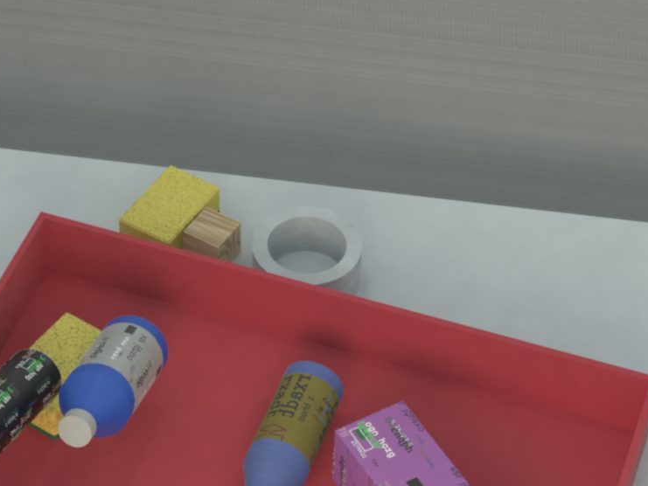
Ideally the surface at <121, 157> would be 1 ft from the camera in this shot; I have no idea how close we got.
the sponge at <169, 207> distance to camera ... 7 ft
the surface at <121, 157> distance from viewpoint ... 8 ft
